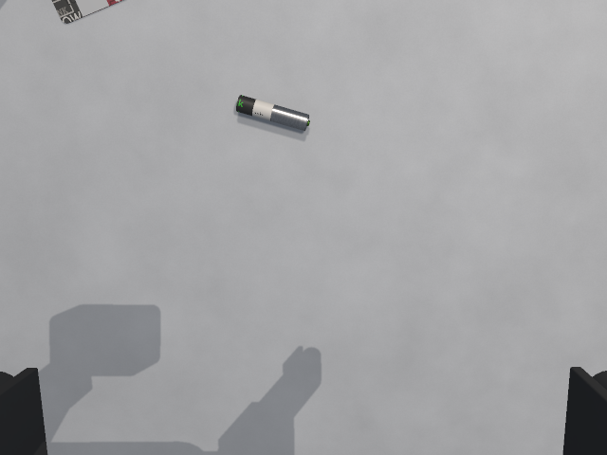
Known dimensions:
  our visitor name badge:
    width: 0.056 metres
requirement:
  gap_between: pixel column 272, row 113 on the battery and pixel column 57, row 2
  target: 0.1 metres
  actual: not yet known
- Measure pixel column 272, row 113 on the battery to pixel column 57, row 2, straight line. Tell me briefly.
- ~0.143 metres
